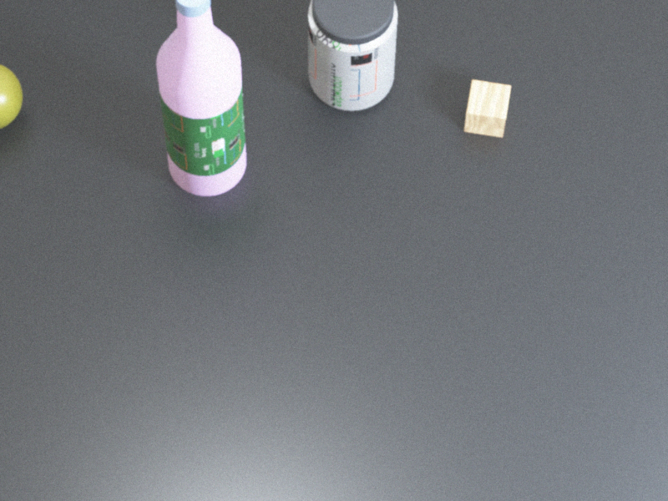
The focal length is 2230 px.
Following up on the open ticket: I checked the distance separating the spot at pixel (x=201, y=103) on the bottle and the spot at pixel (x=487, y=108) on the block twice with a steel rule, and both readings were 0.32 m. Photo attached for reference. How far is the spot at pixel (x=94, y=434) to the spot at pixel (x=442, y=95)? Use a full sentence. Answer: The Euclidean distance from the spot at pixel (x=94, y=434) to the spot at pixel (x=442, y=95) measures 0.5 m.
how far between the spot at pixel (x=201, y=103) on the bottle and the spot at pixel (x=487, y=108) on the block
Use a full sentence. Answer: Between the spot at pixel (x=201, y=103) on the bottle and the spot at pixel (x=487, y=108) on the block, the distance is 0.32 m.
